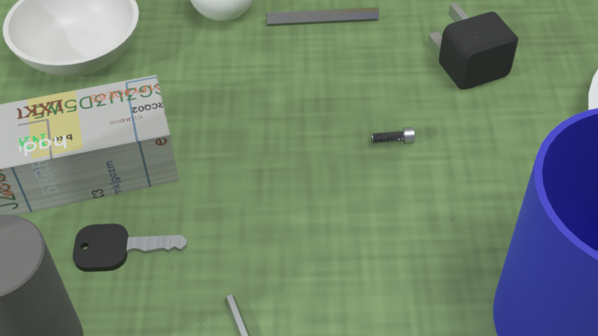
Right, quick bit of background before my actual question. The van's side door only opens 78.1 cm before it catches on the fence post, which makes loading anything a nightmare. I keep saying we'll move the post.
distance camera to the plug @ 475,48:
46.6 cm
